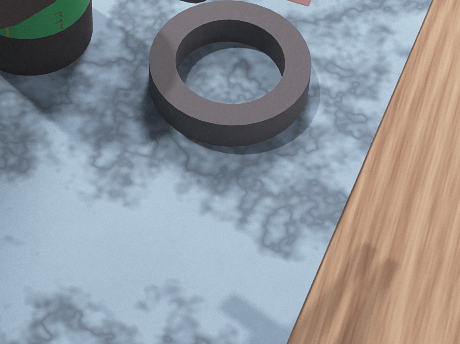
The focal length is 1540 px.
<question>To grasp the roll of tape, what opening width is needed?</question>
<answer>Approximately 0.111 meters.</answer>
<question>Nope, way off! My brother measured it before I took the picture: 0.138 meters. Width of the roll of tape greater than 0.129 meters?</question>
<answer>Yes.</answer>
